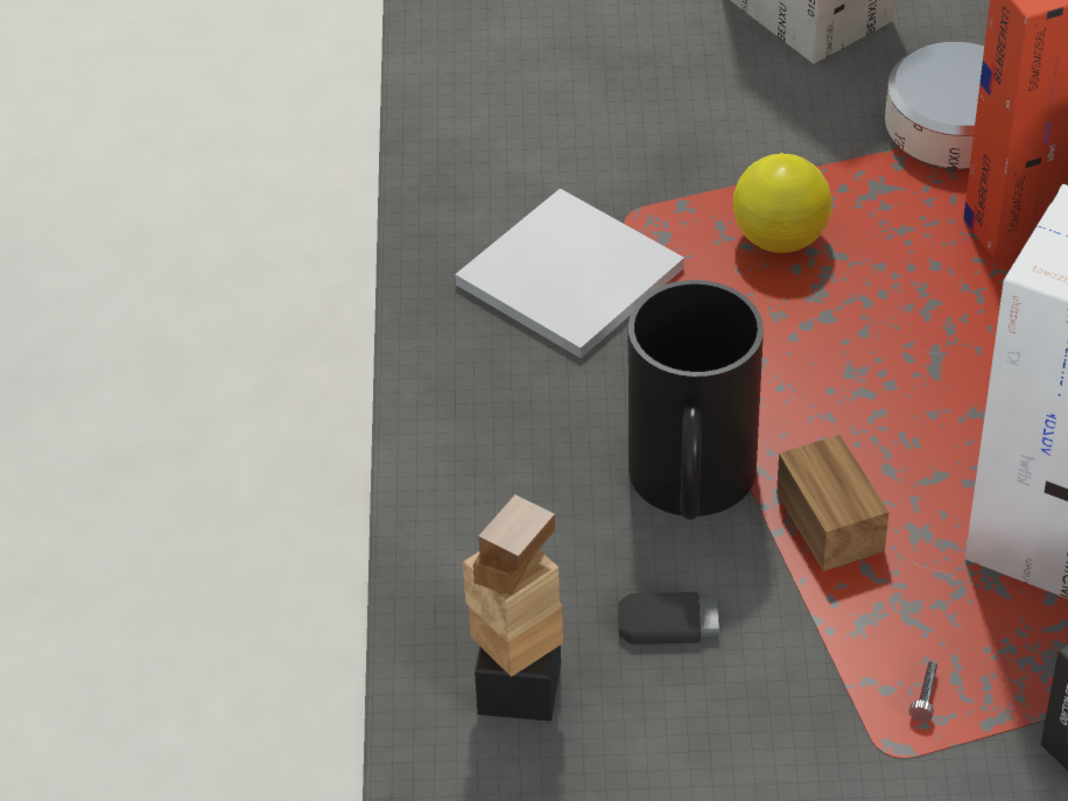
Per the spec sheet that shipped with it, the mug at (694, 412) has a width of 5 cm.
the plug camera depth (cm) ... 103
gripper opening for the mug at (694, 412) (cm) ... 5
